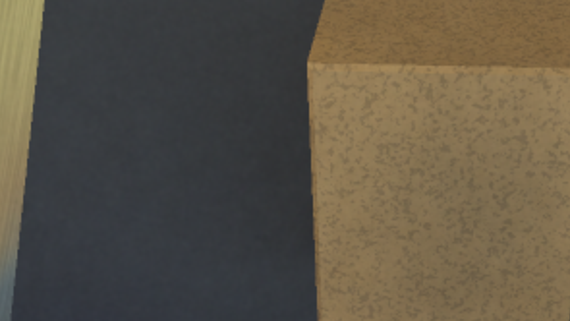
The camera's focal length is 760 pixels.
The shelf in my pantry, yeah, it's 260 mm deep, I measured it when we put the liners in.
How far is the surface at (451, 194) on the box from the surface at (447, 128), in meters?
0.011
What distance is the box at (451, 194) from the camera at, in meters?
0.113
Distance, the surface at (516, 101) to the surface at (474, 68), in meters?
0.008
